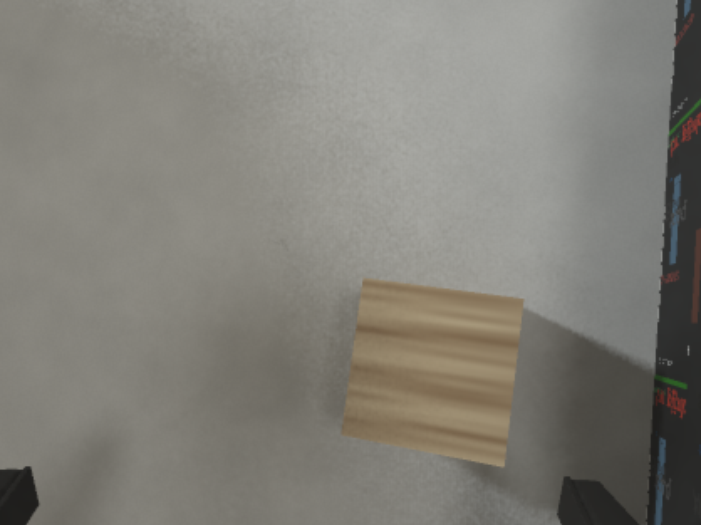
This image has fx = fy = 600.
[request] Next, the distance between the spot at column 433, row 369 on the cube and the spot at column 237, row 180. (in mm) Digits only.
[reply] 98
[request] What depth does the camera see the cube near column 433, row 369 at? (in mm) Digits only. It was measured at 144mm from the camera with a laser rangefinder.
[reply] 144
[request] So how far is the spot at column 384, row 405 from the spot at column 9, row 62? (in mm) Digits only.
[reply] 196
